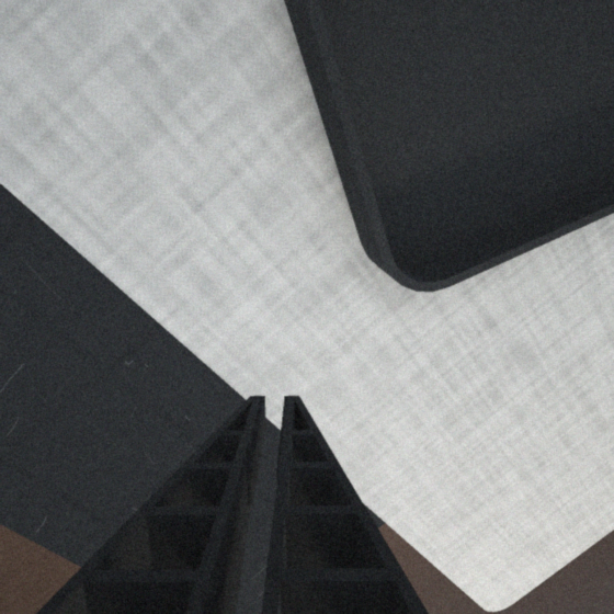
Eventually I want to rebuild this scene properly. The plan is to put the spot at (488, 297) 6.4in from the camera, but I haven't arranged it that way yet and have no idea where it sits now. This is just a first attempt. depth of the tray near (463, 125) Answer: Roughly 6.9in from the viewpoint.
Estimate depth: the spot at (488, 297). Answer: 8.4in from the camera.
